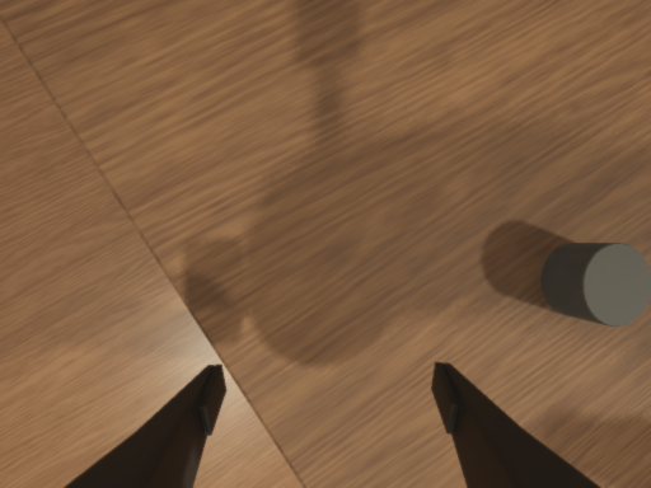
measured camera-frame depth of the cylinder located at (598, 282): 7 inches
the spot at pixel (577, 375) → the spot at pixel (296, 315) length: 7 inches
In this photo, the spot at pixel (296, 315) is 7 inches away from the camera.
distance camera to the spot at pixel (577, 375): 8 inches
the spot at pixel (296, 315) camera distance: 7 inches
